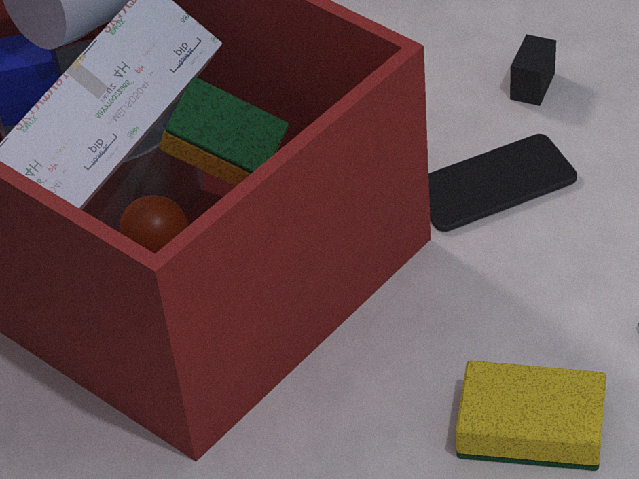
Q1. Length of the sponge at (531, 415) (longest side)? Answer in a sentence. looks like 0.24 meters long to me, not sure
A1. The overall length of the sponge at (531, 415) works out to 0.11 meters.

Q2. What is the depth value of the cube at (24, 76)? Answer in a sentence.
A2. The scene depth at the cube at (24, 76) is 1.4 meters.

